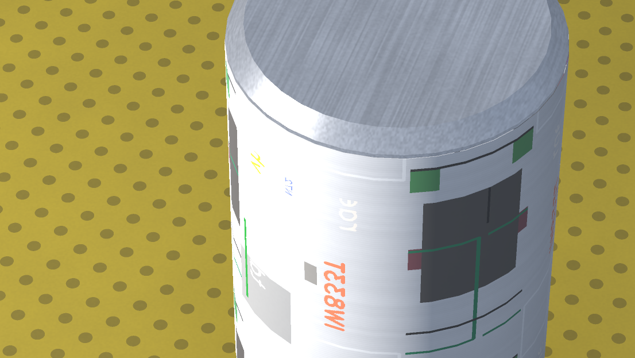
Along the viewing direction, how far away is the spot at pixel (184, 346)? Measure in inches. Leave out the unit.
27
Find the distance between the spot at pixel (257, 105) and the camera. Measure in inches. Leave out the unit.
23.3
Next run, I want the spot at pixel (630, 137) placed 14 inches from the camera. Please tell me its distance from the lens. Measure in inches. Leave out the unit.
29
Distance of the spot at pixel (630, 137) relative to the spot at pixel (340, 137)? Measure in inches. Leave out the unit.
6.8
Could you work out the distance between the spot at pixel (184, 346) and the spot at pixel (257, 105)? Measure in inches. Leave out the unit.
4.4
